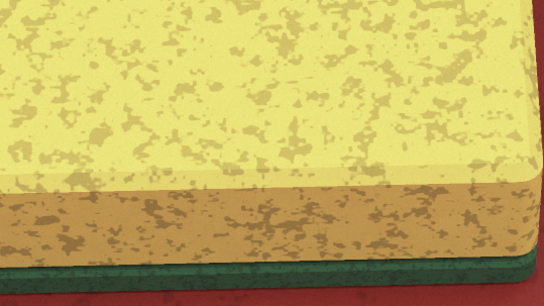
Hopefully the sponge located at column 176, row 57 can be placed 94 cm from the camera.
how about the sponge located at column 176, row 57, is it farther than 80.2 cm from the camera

No.

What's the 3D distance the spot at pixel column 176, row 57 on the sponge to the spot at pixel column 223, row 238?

About 2.8 cm.

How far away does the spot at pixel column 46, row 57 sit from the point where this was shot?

About 66.7 cm.

